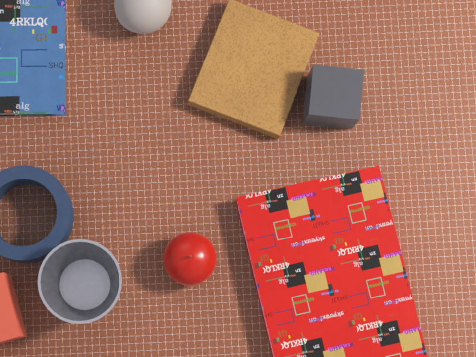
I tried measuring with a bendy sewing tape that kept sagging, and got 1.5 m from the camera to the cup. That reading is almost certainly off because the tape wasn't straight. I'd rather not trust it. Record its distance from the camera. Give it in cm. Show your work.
Physical span: about 9.2 cm
Edges: (50, 311), (110, 251)
Apparent span = sqrt((110 - 50)^2 + (311 - 251)^2) = 85 px
Focal length: about 1130 px
Distance = focal length * physical span / apparent span = 1130 * 9.2 / 85 = 122.3 cm
